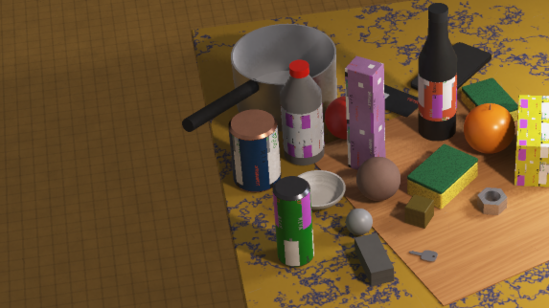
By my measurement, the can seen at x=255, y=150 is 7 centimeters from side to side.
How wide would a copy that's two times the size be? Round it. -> 14 centimeters
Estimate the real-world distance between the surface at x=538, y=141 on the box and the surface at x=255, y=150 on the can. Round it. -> 42 centimeters
